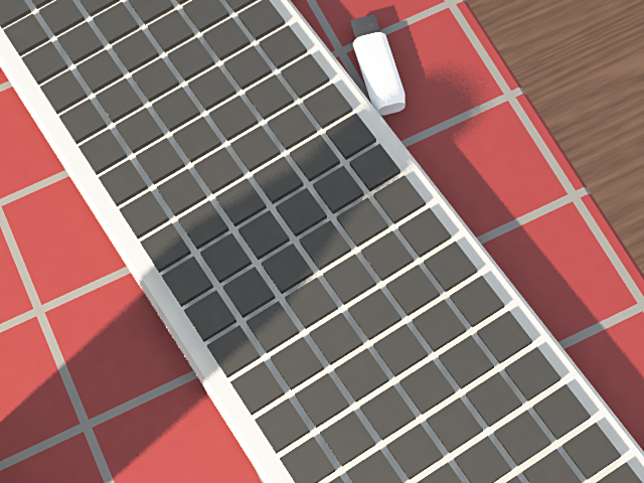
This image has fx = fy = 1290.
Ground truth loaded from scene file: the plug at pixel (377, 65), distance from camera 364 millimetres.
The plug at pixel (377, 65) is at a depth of 364 millimetres.
